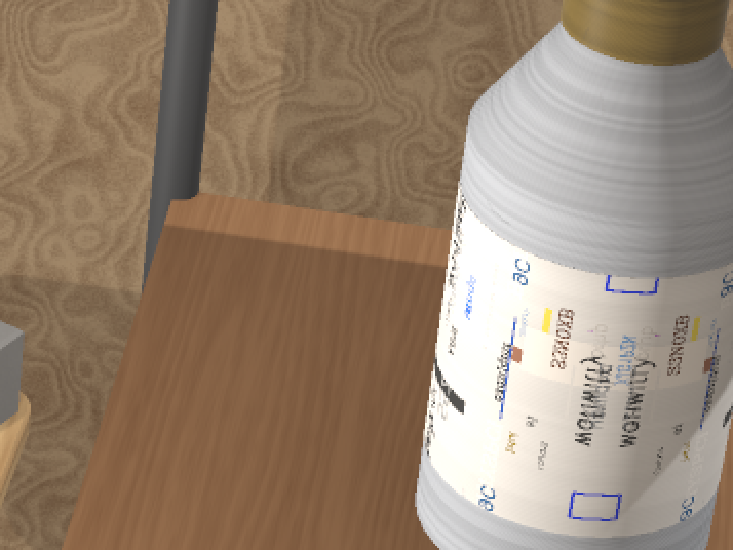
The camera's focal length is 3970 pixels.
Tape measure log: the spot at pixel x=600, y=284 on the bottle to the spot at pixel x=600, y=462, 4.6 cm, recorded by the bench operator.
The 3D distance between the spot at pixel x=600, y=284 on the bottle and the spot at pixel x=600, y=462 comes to 4.6 cm.
